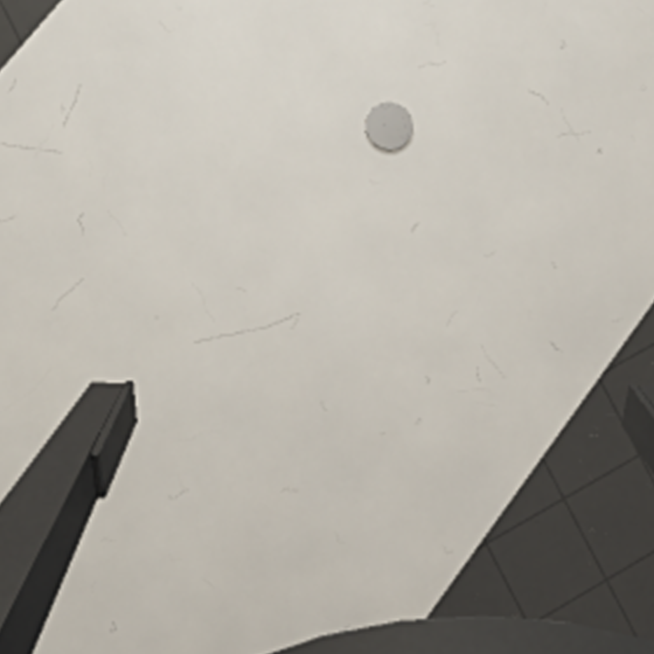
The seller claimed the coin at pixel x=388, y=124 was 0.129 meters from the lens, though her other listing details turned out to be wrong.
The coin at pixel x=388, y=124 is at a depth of 0.359 meters.
